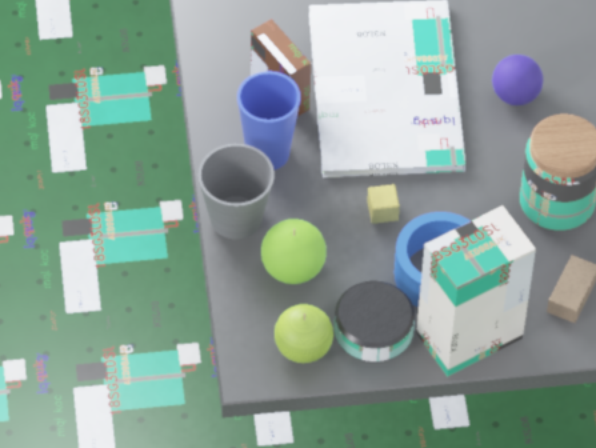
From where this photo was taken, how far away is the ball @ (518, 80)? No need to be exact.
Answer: Roughly 3.4 m
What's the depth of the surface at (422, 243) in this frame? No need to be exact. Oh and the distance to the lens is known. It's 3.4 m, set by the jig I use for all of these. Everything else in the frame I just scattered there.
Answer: 3.4 m
